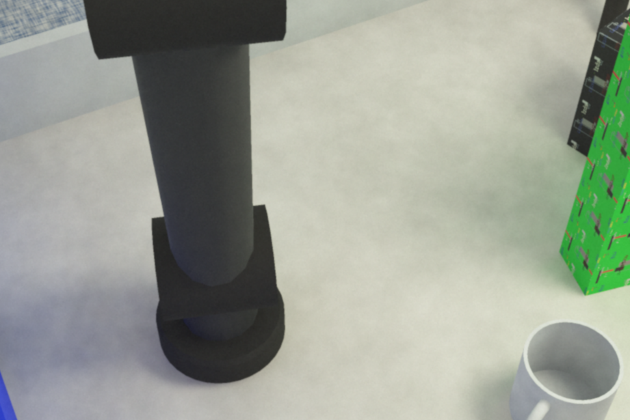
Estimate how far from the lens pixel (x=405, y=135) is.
Pixel (x=405, y=135) sits about 109.9cm away.
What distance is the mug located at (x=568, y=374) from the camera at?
Approximately 89.4cm.
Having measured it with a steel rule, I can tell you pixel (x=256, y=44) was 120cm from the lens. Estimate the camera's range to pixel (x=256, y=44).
120cm from the camera.
